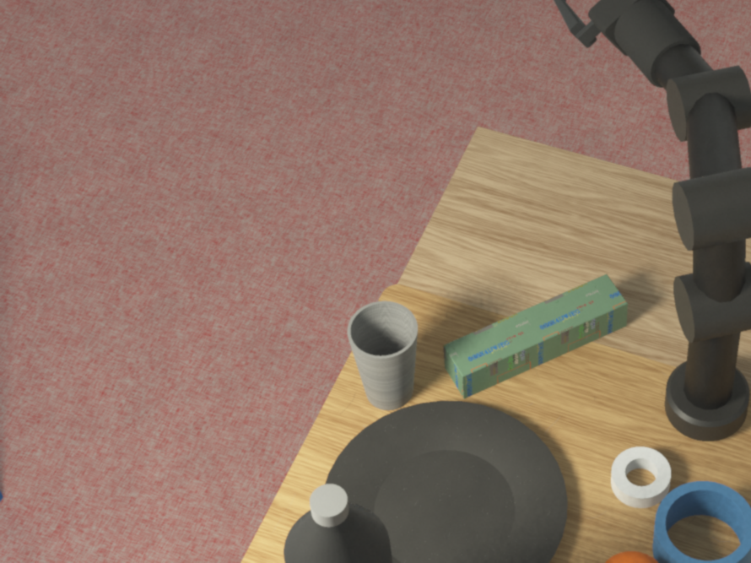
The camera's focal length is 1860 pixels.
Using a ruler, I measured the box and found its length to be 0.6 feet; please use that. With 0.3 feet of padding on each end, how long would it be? 1.2 feet
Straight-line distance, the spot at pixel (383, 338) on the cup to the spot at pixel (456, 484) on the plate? About 0.5 feet
